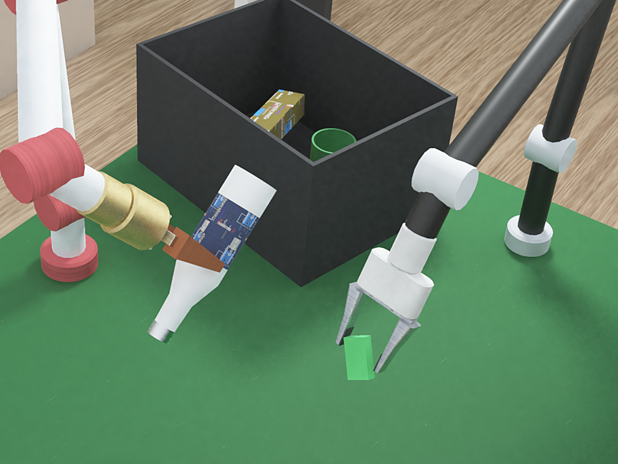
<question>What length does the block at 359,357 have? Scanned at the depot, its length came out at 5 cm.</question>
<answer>From what you told me, 5 cm.</answer>
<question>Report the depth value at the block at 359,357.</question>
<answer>The depth is 134 cm.</answer>
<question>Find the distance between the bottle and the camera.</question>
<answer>It's 130 cm away.</answer>
